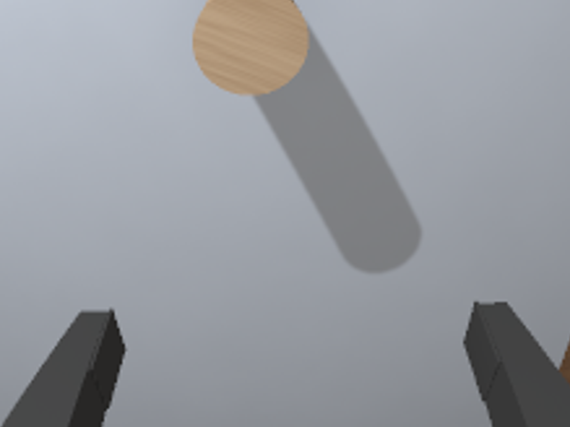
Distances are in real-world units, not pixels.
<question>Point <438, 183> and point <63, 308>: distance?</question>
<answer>28.3 centimetres</answer>
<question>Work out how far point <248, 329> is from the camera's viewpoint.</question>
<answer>38.7 centimetres</answer>
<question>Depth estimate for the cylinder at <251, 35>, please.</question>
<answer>19.4 centimetres</answer>
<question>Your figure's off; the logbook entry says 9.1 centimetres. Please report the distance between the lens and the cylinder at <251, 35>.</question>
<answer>9.1 centimetres</answer>
